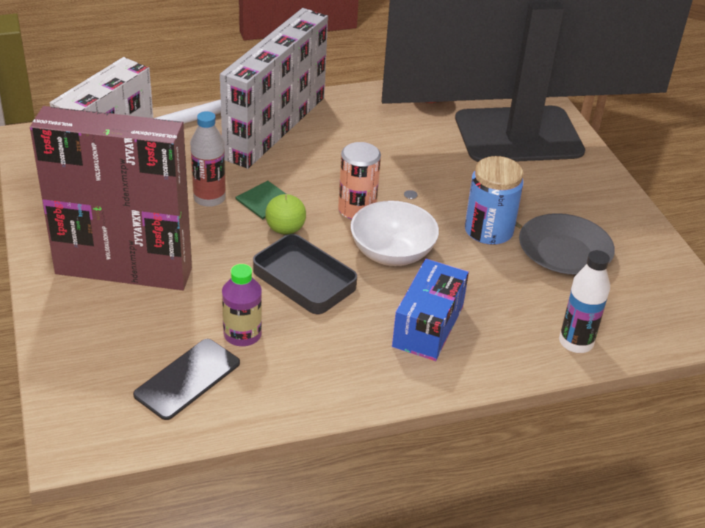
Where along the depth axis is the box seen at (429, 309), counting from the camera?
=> 1.58 m
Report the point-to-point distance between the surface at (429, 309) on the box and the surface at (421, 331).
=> 0.03 m
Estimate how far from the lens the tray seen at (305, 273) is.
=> 1.73 m
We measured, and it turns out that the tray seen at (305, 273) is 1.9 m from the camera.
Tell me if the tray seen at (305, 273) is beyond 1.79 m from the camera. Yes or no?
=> yes
